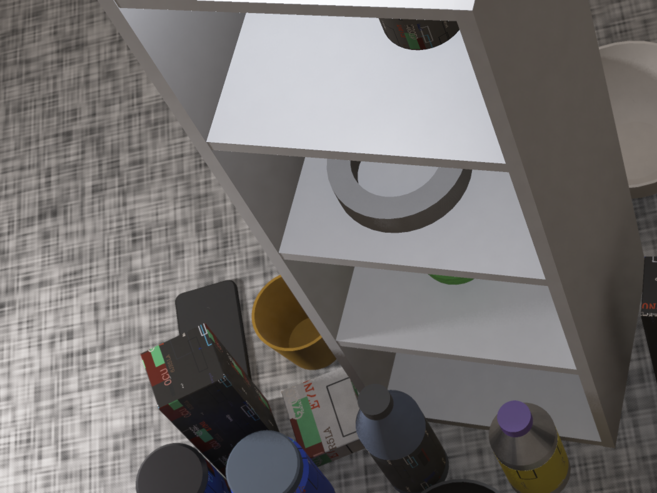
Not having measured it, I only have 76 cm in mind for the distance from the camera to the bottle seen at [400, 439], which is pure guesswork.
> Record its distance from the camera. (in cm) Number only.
141.3
